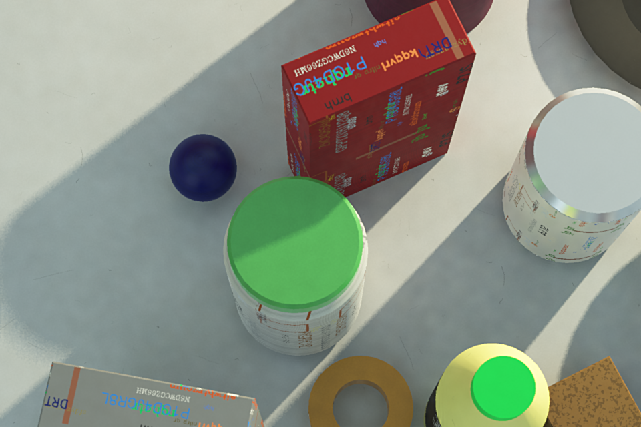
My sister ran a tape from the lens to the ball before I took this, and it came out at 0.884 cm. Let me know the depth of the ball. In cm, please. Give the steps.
0.884 cm can't be right, so I'll go by the picture.
True size ≈ 3.9 cm
Edges: (169, 168), (236, 168)
Size in pixels = 236 - 169 = 67 px
Focal length ≈ 1530 px
Distance from the camera = focal length · true size / size in pixels = 1530 · 3.9 / 67 = 89.1 cm
